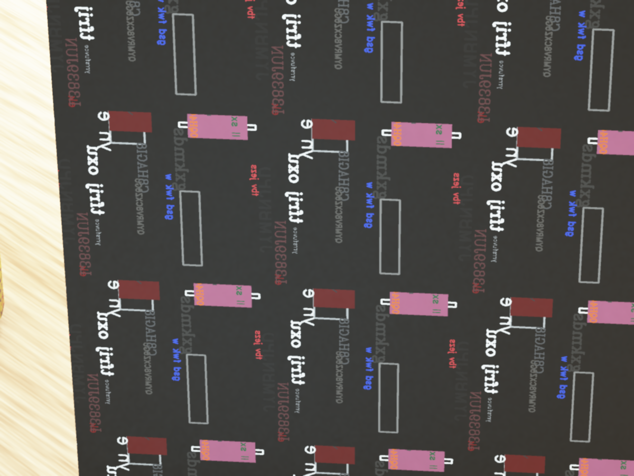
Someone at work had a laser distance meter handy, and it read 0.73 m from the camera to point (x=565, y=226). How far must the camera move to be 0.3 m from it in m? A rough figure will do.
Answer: 0.43
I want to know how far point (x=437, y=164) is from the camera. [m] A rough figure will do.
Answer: 0.72
